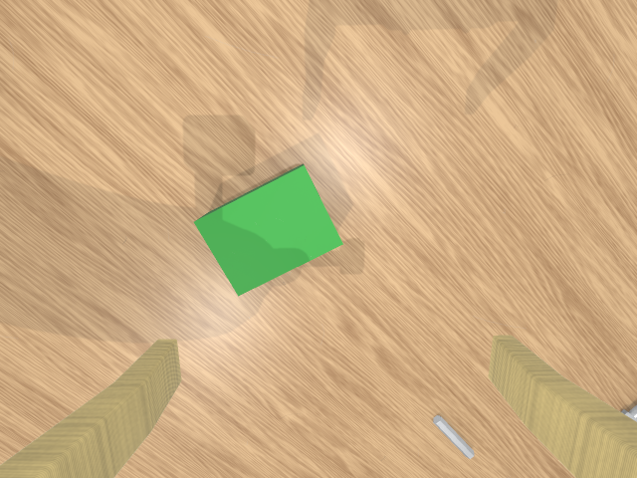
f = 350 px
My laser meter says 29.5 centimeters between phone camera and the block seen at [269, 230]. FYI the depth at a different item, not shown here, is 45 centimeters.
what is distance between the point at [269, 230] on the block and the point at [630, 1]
37.8 centimeters

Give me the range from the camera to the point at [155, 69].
It's 30.7 centimeters away.

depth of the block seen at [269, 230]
29.5 centimeters from the camera.

